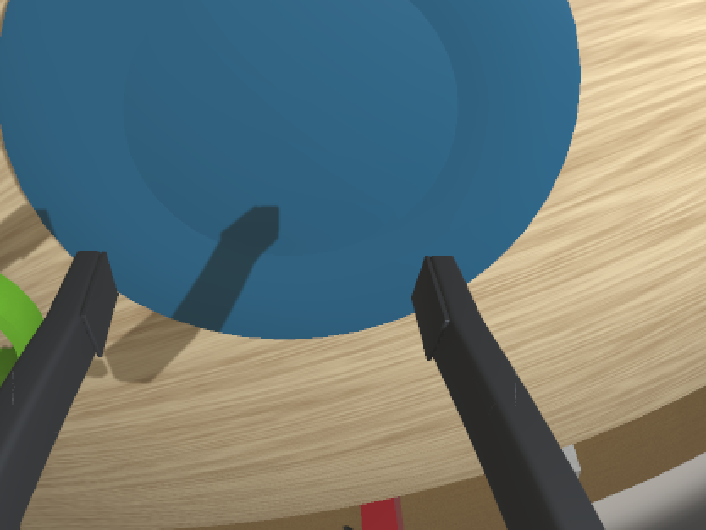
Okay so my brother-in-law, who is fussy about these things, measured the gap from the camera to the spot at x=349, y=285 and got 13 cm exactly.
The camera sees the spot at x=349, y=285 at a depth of 13 cm.
